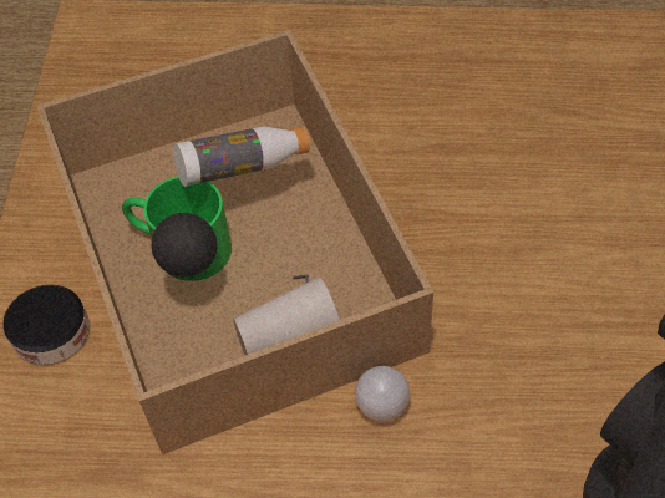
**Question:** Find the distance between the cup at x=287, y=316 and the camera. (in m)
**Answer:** Roughly 1.099 m

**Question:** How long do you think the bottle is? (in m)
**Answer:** Roughly 0.148 m

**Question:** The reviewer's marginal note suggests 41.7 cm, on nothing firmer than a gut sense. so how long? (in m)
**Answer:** Roughly 0.148 m

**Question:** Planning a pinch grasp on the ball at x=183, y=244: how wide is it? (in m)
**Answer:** Roughly 0.064 m

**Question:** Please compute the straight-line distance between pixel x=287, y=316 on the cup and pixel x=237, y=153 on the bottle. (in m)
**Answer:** Roughly 0.19 m

